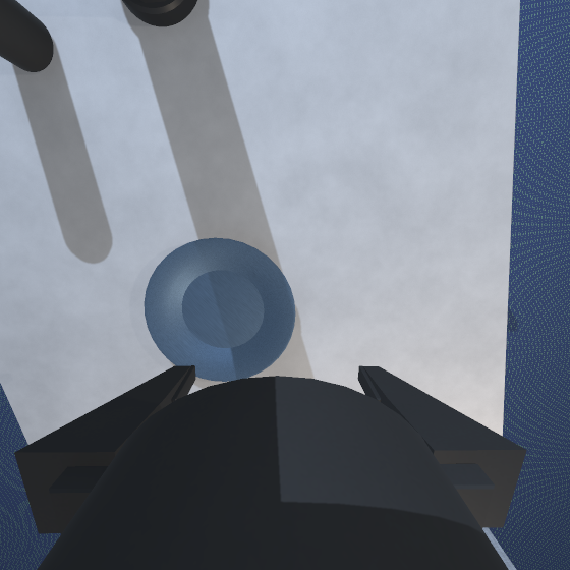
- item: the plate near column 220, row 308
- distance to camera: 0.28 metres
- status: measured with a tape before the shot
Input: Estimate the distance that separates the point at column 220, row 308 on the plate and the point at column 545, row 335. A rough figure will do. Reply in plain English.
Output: It comes to 1.39 metres.
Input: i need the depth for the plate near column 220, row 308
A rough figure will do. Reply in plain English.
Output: The depth is 0.28 metres.
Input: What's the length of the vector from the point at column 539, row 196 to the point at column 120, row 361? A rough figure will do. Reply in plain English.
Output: It comes to 1.35 metres.
